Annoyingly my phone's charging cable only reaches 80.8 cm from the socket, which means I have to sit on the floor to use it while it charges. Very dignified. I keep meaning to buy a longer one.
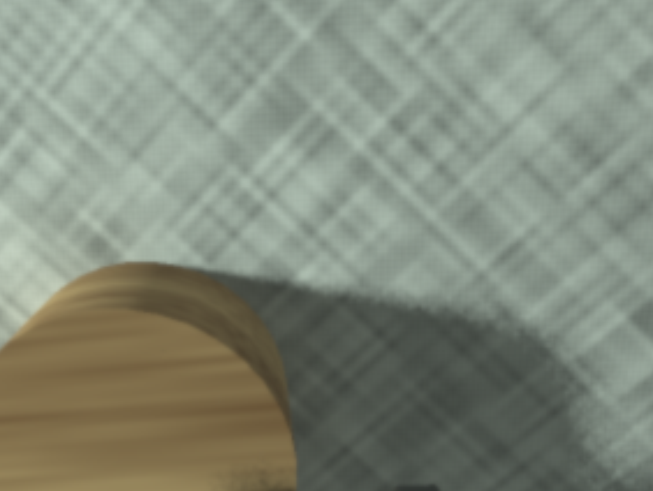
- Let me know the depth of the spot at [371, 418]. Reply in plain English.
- Approximately 14 cm.
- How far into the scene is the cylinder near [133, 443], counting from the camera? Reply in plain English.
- It's 10.3 cm away.
